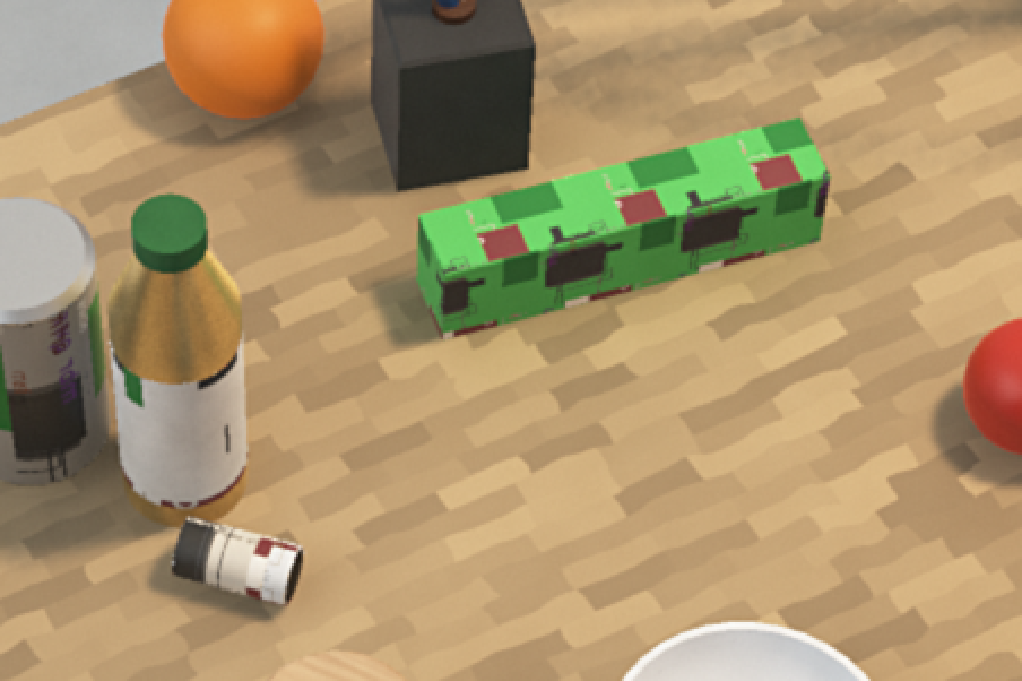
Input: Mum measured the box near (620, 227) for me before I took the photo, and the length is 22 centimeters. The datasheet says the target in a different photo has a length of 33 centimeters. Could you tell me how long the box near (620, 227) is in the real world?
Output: 22 centimeters
